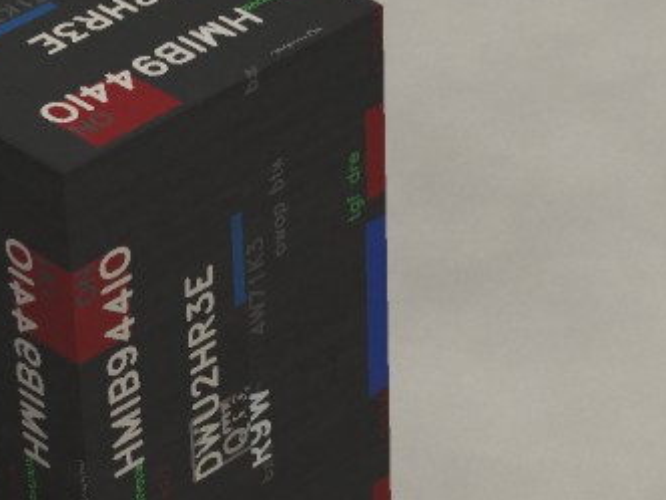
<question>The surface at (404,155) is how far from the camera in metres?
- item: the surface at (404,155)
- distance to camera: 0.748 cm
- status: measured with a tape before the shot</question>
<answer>Roughly 0.748 m. The 0.748 cm figure must have the wrong number or unit.</answer>
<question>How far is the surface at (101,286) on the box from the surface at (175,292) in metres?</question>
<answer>0.017 m</answer>
